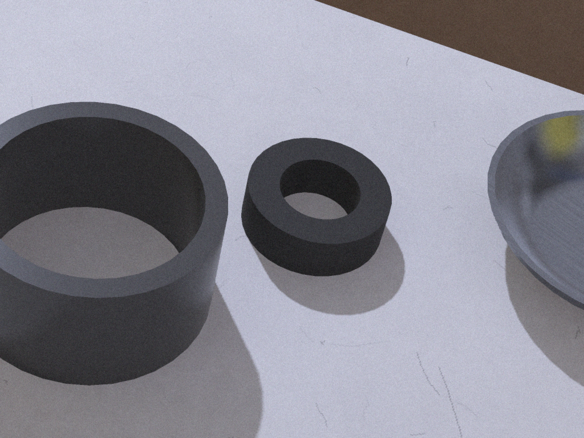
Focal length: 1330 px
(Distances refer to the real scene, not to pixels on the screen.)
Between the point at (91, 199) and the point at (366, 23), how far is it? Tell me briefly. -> Around 178 millimetres.
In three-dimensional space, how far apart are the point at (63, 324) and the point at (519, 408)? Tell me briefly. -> roughly 168 millimetres
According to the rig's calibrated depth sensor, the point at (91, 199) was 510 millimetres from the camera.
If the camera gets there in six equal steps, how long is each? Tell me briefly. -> That comes to 85 millimetres.
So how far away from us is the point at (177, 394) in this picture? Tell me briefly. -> It's 461 millimetres away.
